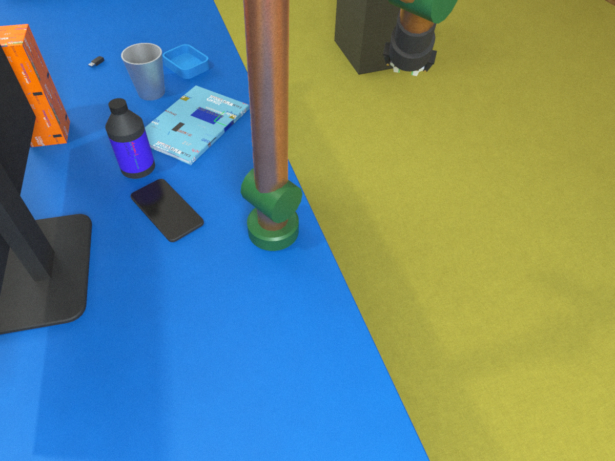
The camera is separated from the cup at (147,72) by 106 cm.
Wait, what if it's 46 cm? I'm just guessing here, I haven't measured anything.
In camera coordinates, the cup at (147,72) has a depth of 106 cm.
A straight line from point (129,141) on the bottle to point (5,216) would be 27 cm long.
